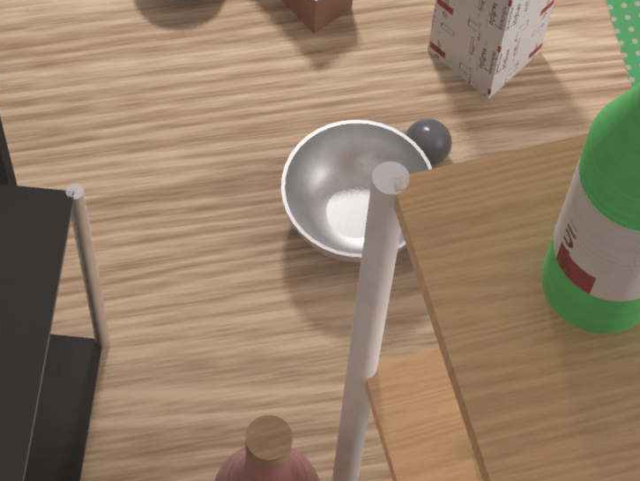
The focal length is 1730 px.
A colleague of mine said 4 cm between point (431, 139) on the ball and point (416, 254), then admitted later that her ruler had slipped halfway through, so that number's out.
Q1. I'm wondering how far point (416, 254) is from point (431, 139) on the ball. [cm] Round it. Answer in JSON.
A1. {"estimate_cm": 62}

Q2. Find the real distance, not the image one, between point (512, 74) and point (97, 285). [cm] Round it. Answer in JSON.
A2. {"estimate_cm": 46}

